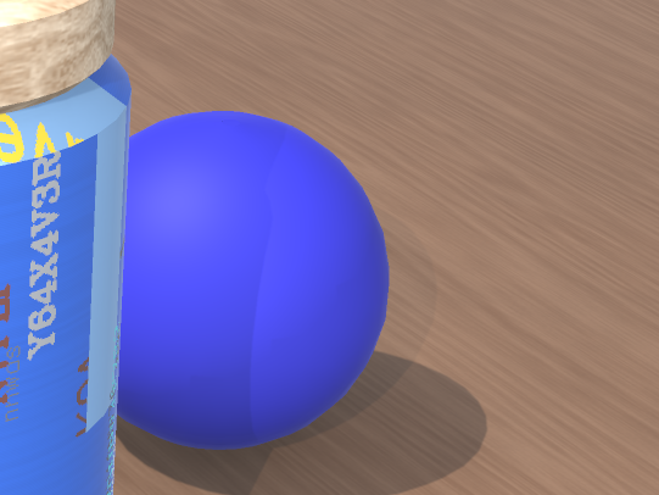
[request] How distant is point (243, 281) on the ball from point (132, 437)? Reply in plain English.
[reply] 5.7 centimeters
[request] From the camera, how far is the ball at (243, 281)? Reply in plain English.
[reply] 46 centimeters or so.
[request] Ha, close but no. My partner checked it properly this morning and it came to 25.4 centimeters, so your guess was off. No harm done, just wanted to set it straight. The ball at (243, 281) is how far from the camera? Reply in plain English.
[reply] 25.4 centimeters.
